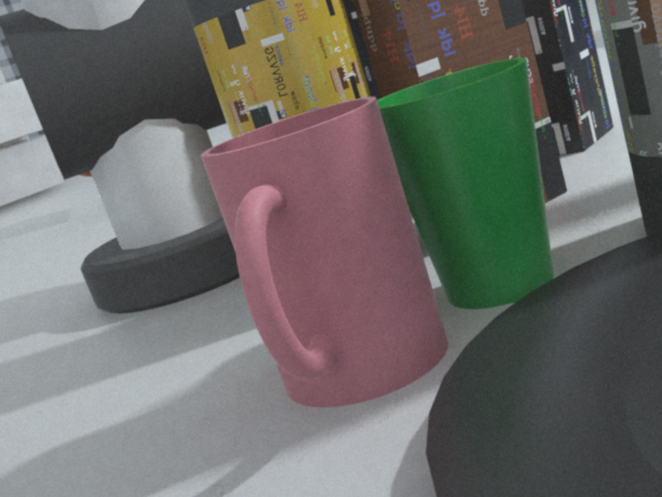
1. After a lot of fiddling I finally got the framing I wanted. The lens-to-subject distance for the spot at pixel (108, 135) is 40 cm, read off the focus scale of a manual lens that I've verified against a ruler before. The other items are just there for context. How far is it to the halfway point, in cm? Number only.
20
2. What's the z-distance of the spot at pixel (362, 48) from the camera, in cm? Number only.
49.7
